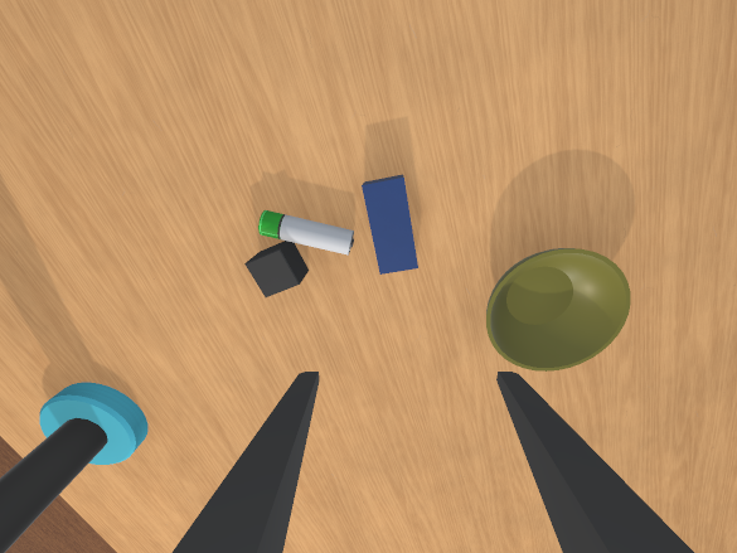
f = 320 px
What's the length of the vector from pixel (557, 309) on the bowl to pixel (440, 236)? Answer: 11.2 centimeters.
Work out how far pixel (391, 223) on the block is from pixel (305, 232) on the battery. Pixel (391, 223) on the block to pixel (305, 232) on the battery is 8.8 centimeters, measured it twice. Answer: 8.8 centimeters.
